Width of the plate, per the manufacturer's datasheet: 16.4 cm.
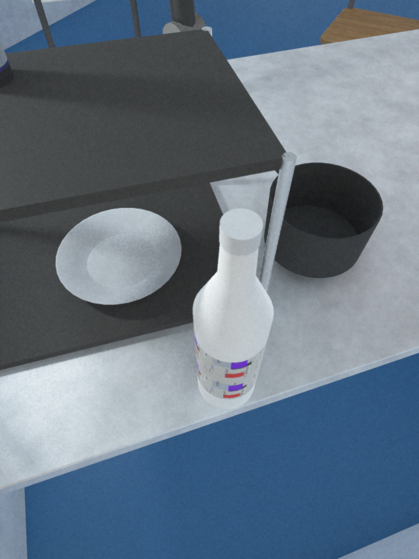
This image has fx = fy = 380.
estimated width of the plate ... 16.4 cm
